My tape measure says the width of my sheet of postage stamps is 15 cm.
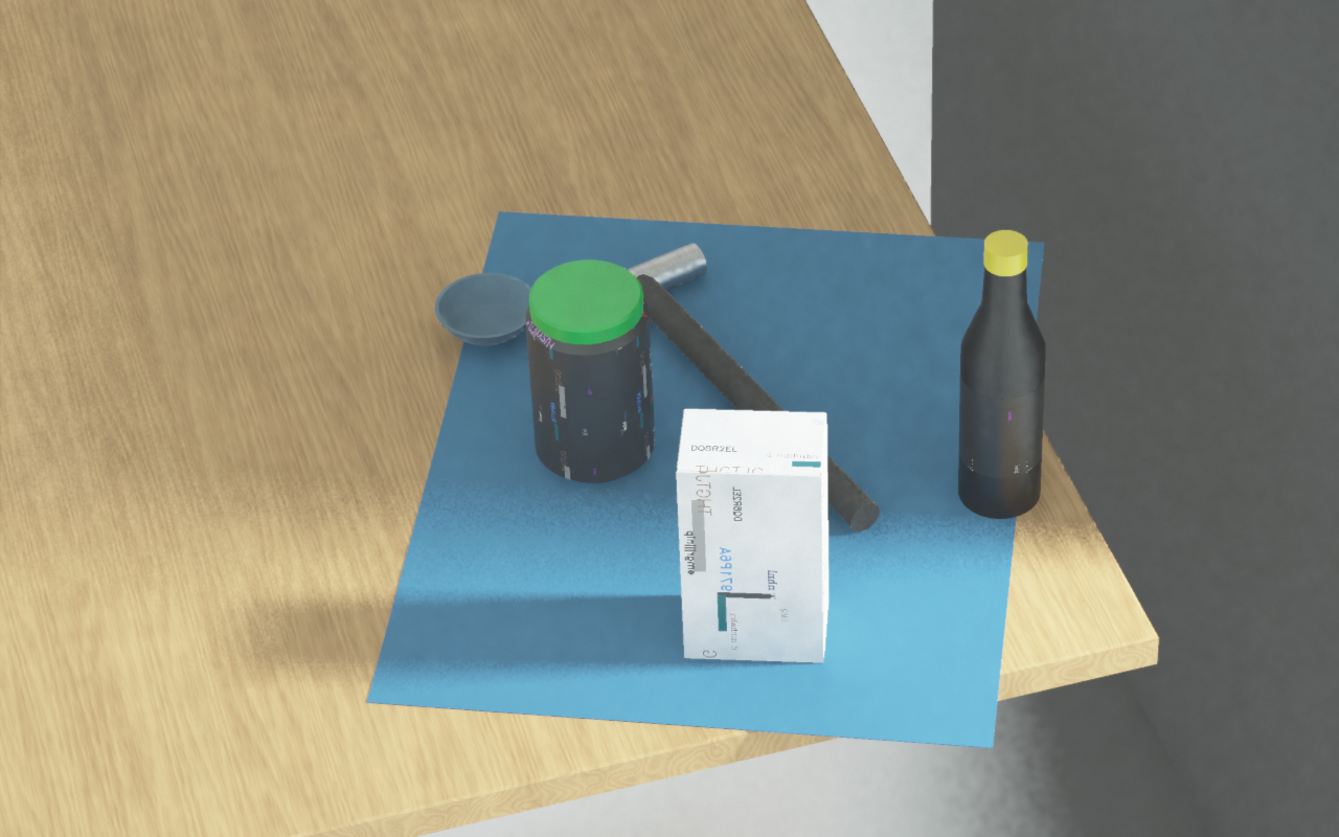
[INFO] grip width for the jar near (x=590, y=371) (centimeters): 9
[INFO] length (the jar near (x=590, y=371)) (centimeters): 16
